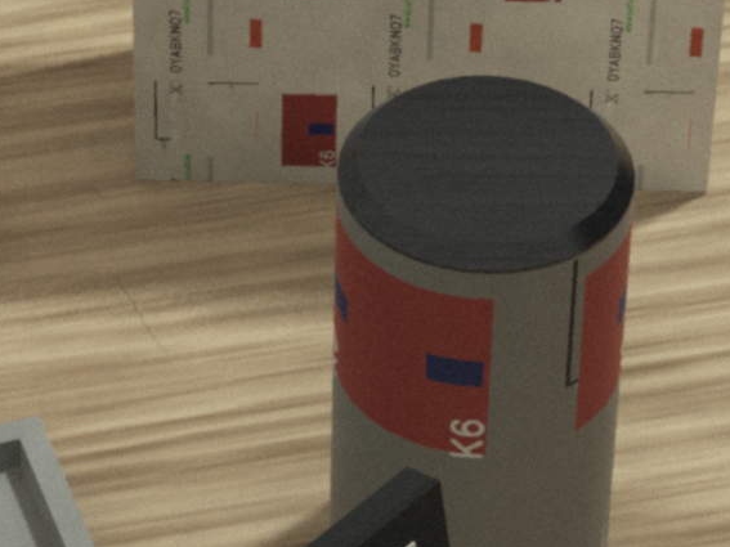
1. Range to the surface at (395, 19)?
45.3 in.
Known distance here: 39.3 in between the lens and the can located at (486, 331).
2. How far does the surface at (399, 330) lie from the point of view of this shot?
39.6 in.
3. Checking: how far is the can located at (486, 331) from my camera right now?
39.3 in.
